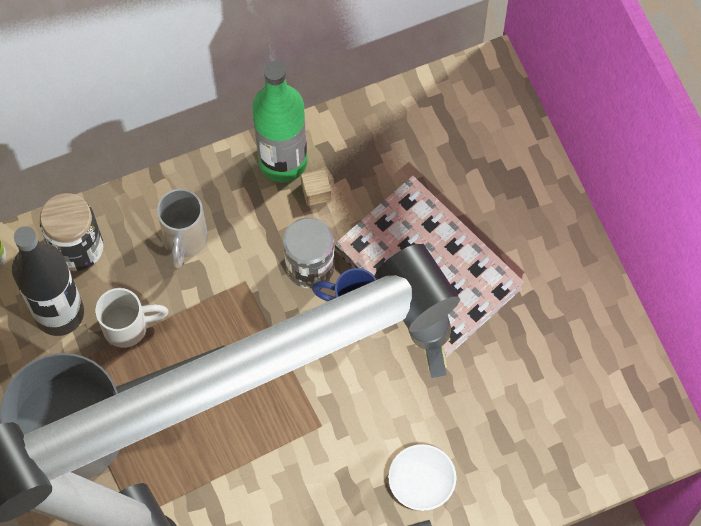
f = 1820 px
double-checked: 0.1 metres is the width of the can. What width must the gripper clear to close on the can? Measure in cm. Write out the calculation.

Real size = 10.0 cm (your figure)
So the width is 10.0 cm.
